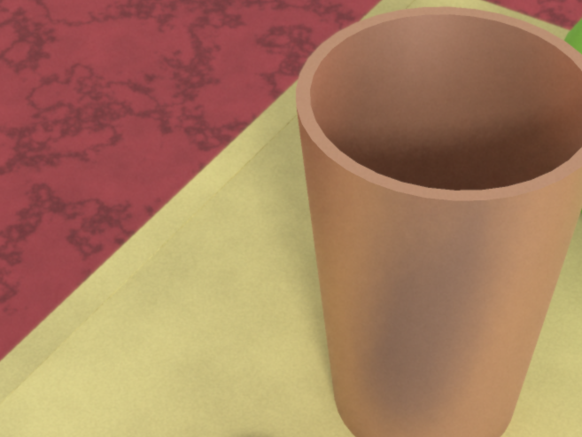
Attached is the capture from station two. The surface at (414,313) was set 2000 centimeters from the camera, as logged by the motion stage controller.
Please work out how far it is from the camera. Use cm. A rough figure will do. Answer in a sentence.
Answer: I think there's been a mix-up: it looks like 30 centimeters, not 2000 centimeters.
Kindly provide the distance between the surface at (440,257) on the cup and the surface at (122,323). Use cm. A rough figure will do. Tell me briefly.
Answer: 12 centimeters or so.
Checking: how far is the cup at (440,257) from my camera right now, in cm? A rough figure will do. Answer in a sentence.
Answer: The cup at (440,257) sits about 29 centimeters away.
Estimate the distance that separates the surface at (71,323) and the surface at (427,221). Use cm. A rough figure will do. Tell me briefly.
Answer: Roughly 13 centimeters.
